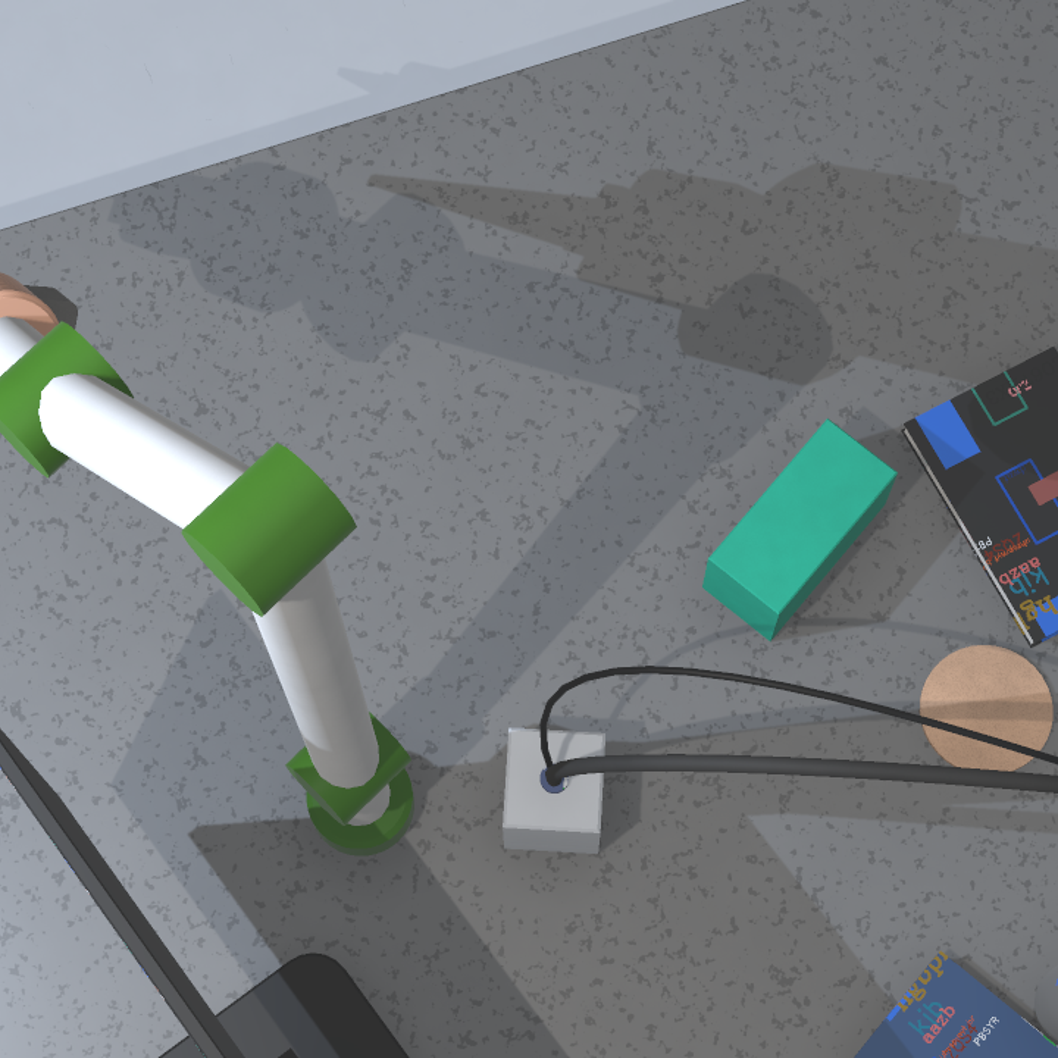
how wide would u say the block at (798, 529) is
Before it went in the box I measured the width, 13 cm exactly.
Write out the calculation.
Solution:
Actual size = 13.0 cm (given)
Answer: 13.0 cm
